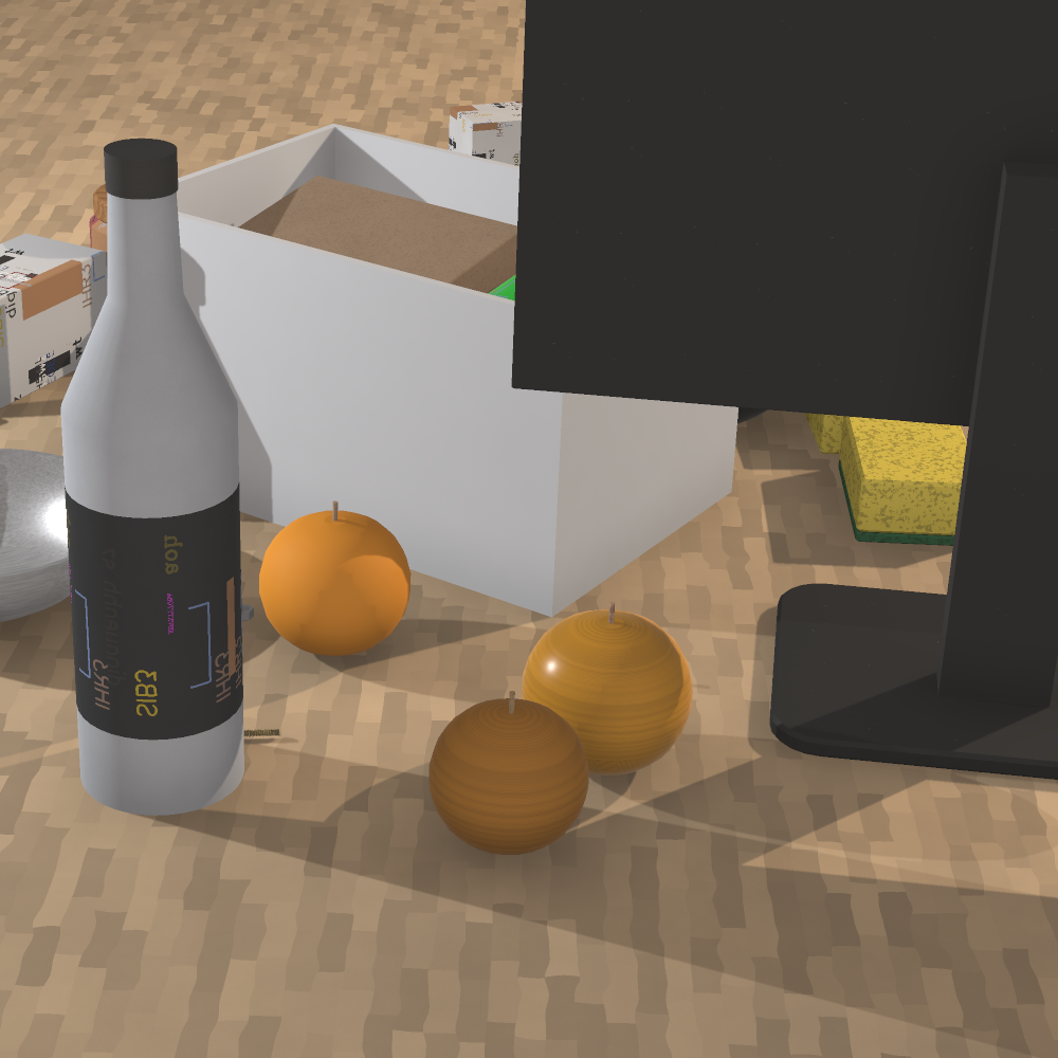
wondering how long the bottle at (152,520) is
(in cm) 30.6cm
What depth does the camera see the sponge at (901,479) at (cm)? 132.9cm
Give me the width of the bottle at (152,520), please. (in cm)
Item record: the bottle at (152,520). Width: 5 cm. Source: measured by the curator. 5cm
